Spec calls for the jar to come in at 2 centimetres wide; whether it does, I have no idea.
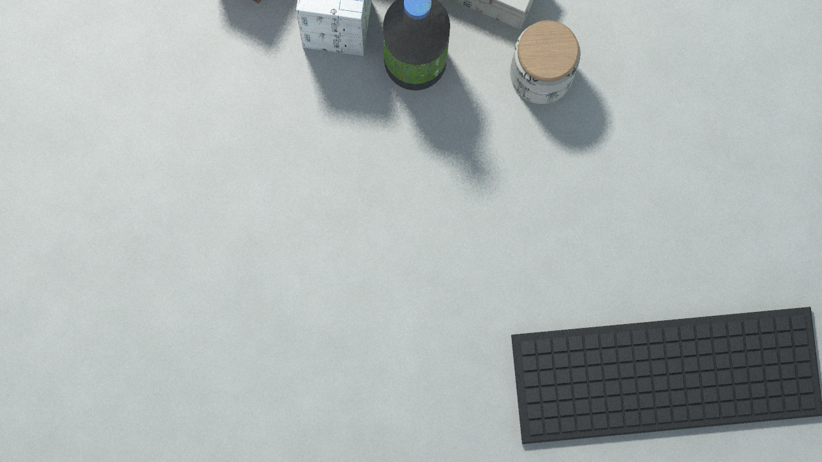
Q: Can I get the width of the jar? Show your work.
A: Depth ~ 278.7 cm
Opposite edges: (514, 54), (576, 69)
Span in the image = sqrt((576 - 514)**2 + (69 - 54)**2) = 64 px
Focal length ~ 2420 px
Actual span = depth * span in the image / focal length = 278.7 * 64 / 2420 = 7.4 cm
